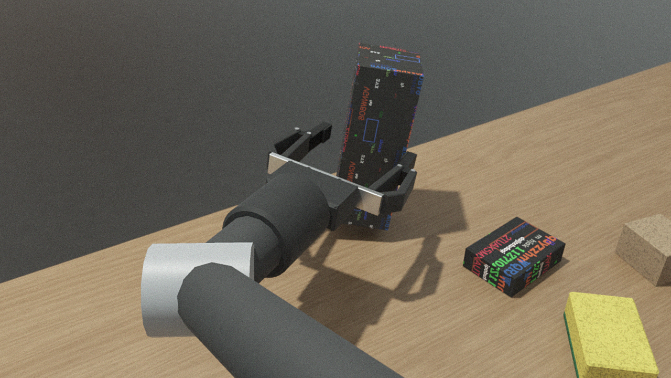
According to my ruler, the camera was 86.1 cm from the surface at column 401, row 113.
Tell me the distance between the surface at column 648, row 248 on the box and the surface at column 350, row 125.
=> 44.9 cm
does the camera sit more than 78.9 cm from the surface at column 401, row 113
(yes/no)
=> Yes
